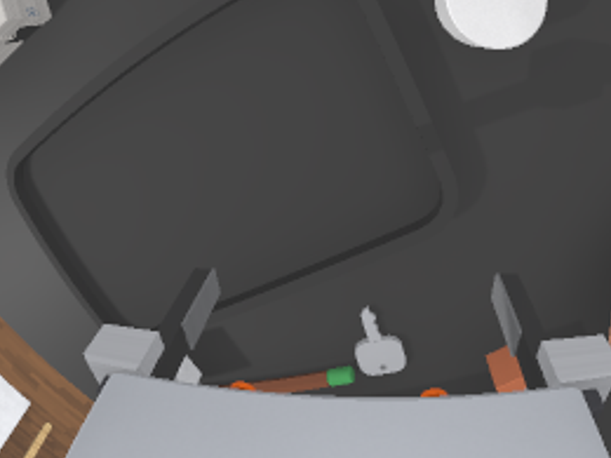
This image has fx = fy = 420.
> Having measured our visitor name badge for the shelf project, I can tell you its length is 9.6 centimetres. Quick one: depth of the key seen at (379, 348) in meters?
Roughly 0.208m.
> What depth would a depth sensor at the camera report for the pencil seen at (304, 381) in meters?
Estimated at 0.22m.
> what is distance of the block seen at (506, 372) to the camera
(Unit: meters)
0.189m from the camera.
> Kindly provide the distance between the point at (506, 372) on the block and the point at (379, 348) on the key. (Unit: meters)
Roughly 0.067m in a straight line.
